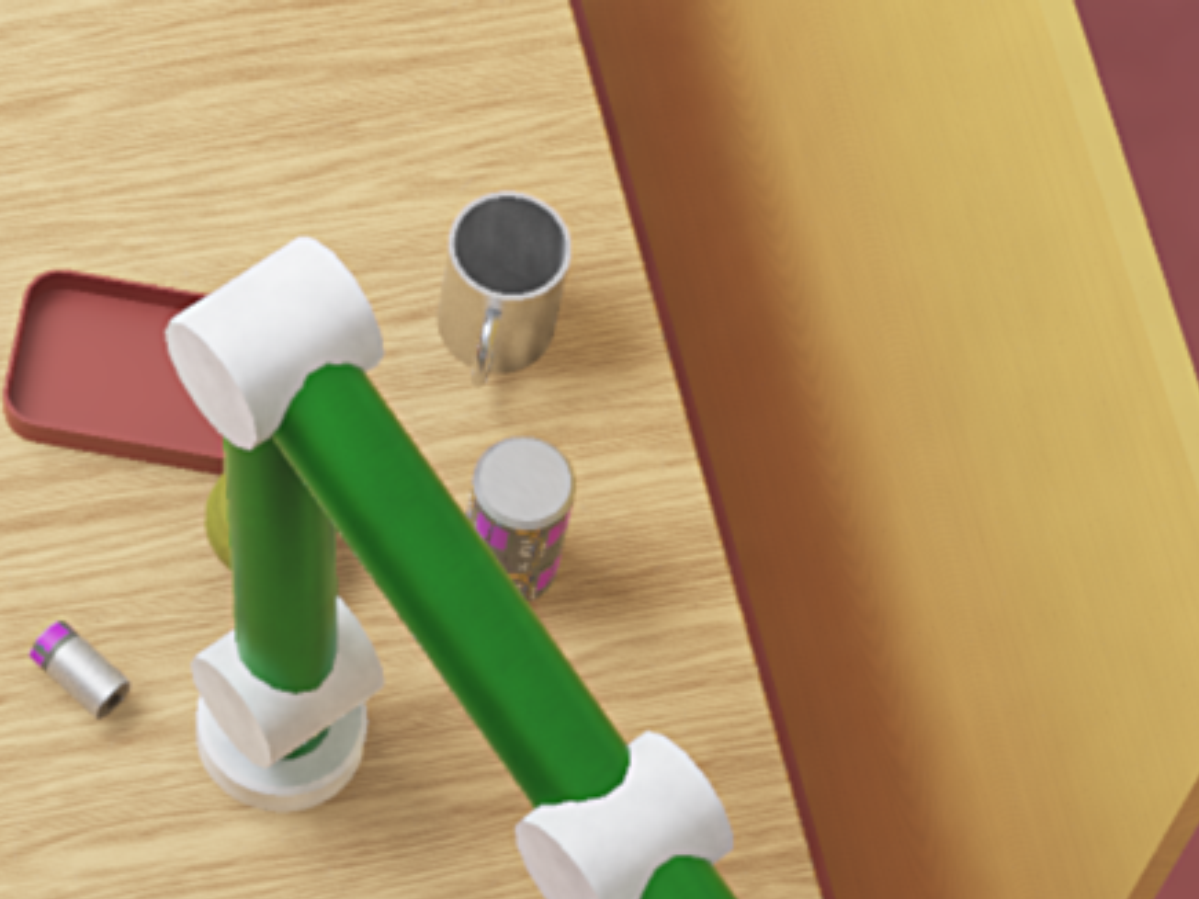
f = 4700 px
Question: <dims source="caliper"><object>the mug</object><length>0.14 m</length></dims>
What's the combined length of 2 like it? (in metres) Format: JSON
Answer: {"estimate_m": 0.28}

